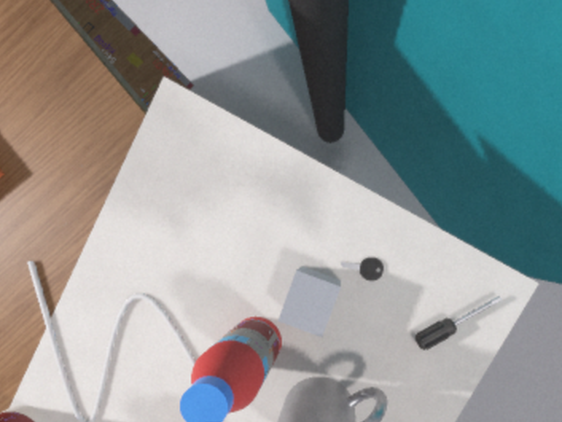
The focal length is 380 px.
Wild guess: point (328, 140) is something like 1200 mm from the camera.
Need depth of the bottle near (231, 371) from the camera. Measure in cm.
25
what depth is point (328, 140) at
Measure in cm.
127.7
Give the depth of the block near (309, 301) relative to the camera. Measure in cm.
31.9
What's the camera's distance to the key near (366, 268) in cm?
35.8
